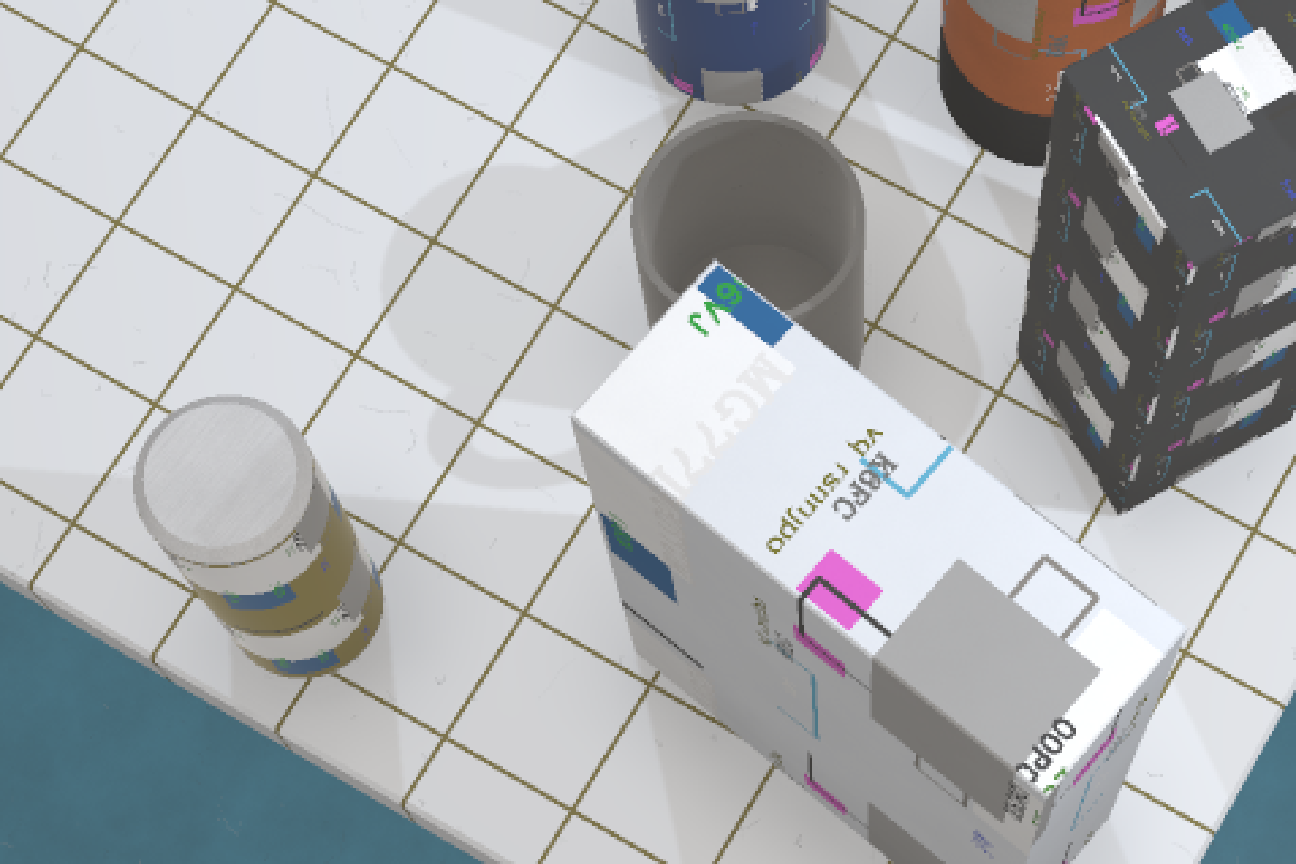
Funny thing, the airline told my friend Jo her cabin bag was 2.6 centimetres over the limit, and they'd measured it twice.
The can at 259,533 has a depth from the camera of 79.5 centimetres.
